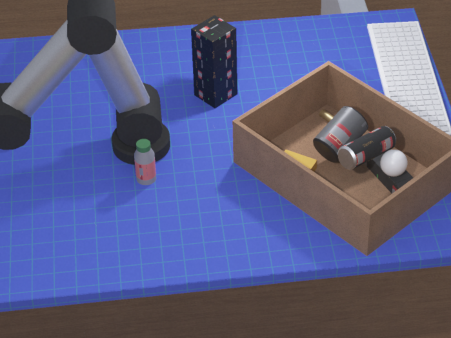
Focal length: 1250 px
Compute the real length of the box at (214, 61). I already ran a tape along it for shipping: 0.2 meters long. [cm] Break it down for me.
Real span: about 20.0 cm (from the question)
So the length is 20.0 cm.
